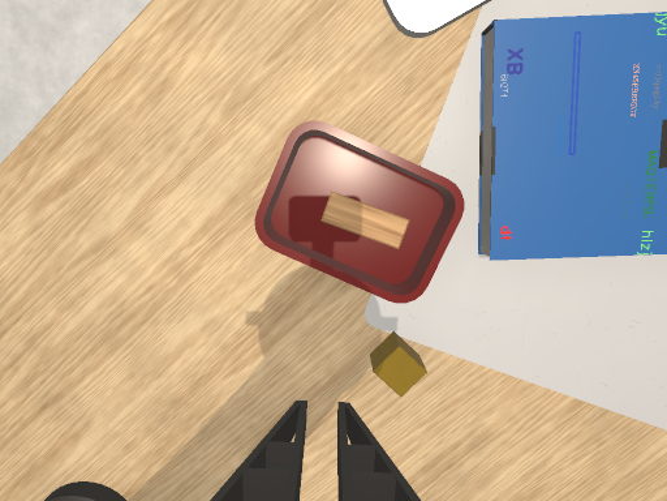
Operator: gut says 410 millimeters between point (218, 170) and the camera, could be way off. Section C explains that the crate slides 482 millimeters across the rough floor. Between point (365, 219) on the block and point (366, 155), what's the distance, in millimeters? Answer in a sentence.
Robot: I'd say 49 millimeters.
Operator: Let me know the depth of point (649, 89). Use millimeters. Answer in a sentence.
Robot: It's about 290 millimeters away.
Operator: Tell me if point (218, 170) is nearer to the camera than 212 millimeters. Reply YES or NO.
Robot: NO
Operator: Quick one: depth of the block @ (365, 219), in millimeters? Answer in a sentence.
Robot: Its depth is about 315 millimeters.
